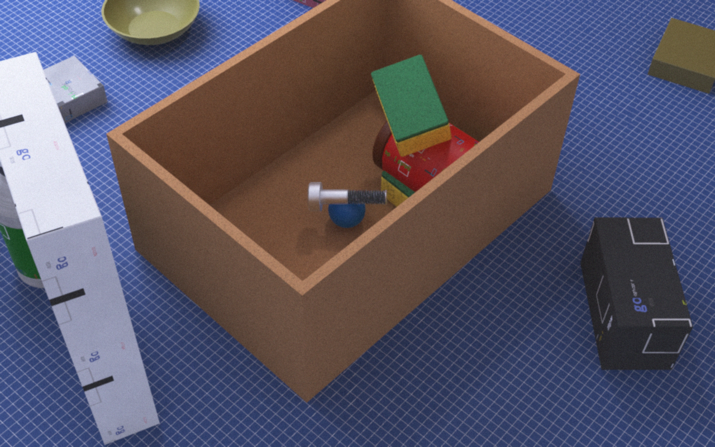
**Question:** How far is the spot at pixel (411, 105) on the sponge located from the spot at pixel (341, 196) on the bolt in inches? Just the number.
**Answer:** 4.6

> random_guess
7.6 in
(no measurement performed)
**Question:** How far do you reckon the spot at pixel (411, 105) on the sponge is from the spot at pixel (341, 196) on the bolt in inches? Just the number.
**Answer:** 4.6

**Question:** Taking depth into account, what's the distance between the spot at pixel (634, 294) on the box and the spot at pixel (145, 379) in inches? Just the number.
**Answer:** 17.7

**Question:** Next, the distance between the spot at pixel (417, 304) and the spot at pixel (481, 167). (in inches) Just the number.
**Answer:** 6.4

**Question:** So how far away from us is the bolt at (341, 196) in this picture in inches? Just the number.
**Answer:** 39.4

